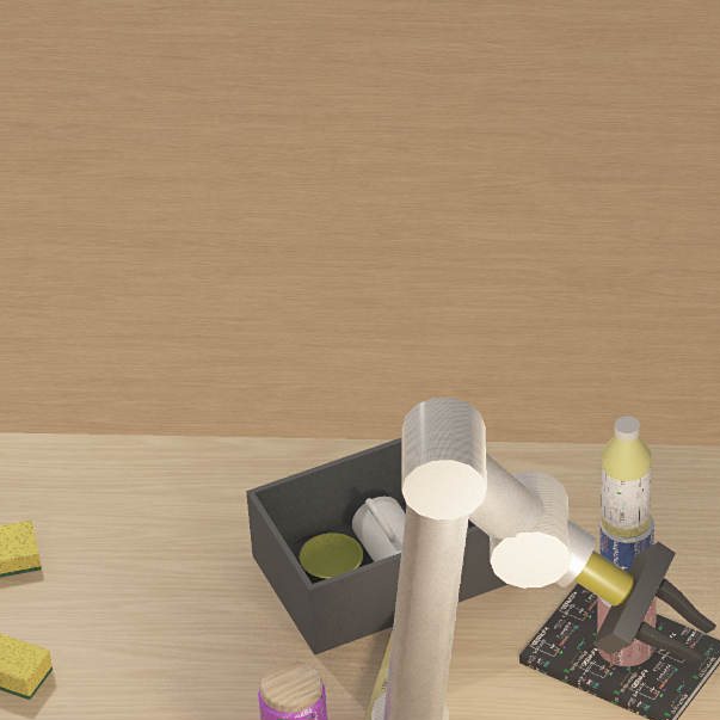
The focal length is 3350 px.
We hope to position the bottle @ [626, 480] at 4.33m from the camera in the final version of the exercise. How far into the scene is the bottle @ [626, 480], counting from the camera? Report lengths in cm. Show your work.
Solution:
Real span ≈ 5.7 cm
Endpoints: (602, 477), (650, 477)
Span in the image = 650 - 602 = 48 px
Distance = focal length · real span / span in the image = 3350 · 5.7 / 48 = 397.8 cm
